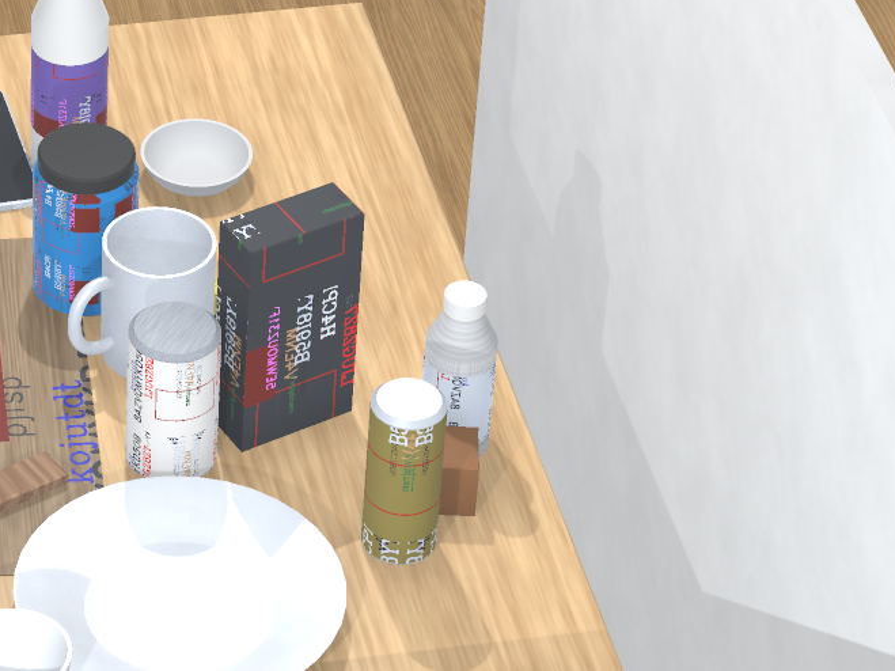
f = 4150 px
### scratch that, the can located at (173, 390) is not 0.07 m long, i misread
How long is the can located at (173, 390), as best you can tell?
0.13 m

